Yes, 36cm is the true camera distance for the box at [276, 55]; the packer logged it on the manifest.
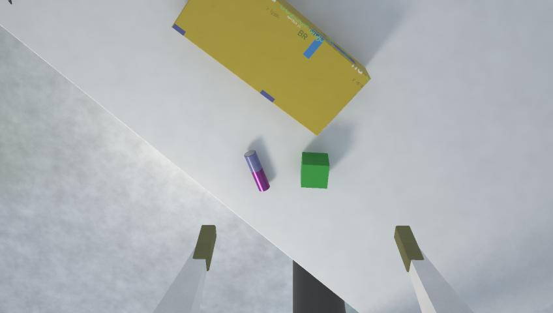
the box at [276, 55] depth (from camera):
36cm
